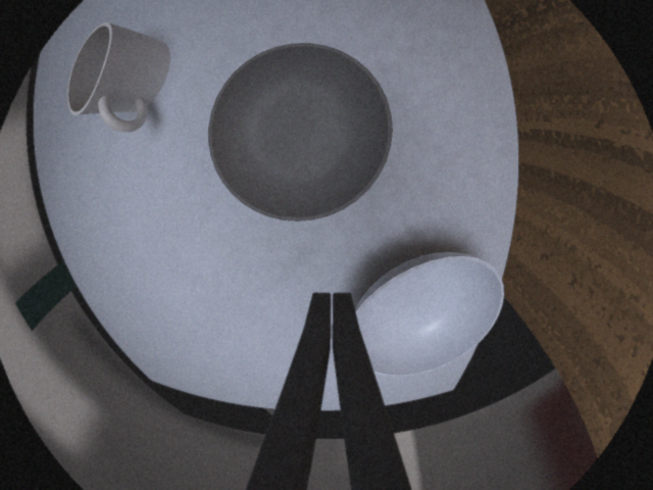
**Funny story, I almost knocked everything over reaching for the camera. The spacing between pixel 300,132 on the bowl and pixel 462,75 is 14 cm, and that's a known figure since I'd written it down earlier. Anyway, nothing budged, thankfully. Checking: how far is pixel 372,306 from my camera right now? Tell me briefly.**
The distance from the camera to pixel 372,306 is 19.3 cm.

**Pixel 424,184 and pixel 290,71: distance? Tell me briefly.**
Going straight from pixel 424,184 to pixel 290,71 covers 12.9 cm.

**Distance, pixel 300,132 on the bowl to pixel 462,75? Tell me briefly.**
The direct distance between pixel 300,132 on the bowl and pixel 462,75 works out to 14 cm.

